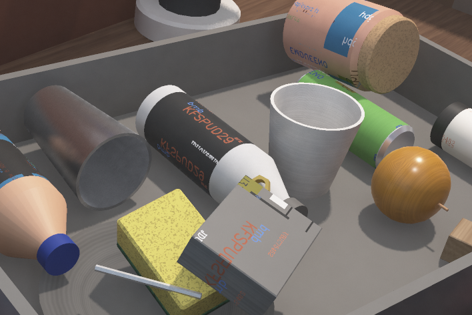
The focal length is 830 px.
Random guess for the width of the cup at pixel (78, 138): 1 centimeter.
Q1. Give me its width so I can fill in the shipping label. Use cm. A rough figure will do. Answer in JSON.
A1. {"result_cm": 7}

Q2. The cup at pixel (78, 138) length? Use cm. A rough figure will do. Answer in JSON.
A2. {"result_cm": 13}

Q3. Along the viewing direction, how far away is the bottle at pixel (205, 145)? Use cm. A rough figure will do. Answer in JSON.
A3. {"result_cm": 74}

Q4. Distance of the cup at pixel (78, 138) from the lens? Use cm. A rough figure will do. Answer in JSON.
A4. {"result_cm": 70}

